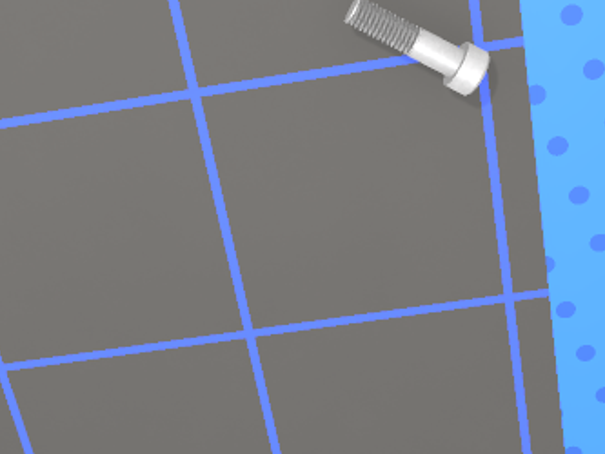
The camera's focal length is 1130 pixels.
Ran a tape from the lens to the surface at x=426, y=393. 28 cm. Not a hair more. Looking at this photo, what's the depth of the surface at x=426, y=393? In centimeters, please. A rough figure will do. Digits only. 28
